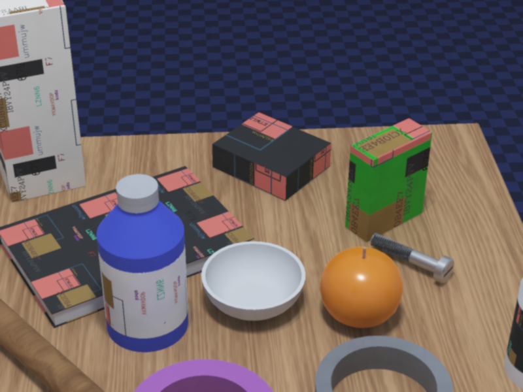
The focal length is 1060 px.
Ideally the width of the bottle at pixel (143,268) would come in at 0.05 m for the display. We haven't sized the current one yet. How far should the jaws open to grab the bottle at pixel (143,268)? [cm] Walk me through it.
Distance from the camera: about 78.5 cm
Opposite edges: (100, 265), (185, 260)
Size in the image = sqrt((185 - 100)^2 + (265 - 260)^2) = 85 px
Physical size = distance from the camera * size in the image / focal length = 78.5 * 85 / 1060 = 6.3 cm
